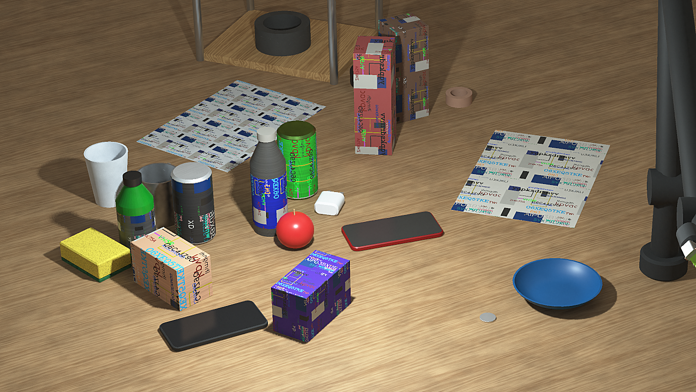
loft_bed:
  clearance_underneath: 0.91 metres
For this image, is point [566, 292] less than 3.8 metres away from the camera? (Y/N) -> Y.
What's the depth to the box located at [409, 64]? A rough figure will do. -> 3.2 metres.
